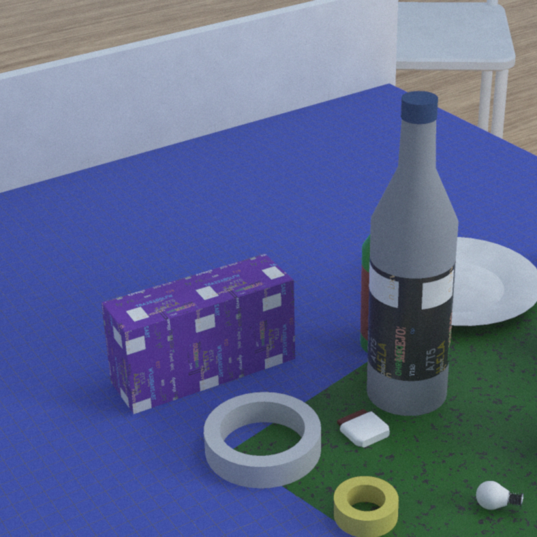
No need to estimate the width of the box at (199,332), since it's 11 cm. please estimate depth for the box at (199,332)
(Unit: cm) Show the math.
Actual size = 11.0 cm (given)
Endpoints: (186, 277), (218, 384)
Apparent size = sqrt((218 - 186)^2 + (384 - 277)^2) = 112 px
Focal length ≈ 1130 px
Depth = focal length * actual size / apparent size = 1130 * 11.0 / 112 = 111.0 cm
